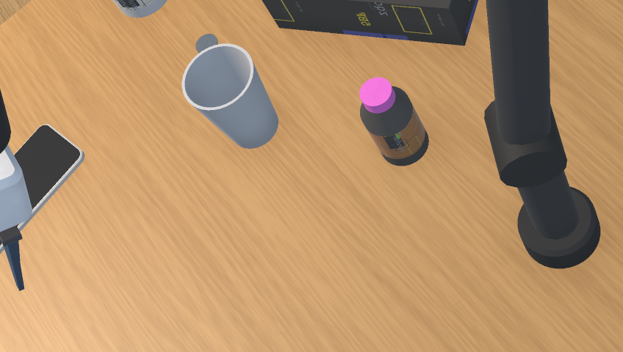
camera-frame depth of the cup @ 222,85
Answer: 1288 millimeters
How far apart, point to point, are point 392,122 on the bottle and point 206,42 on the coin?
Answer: 294 millimeters
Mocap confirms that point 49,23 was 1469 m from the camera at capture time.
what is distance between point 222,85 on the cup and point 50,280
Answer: 263 millimeters
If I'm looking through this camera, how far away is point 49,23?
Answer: I think there's been a mix-up: it looks like 1469 millimeters, not 1469 m.
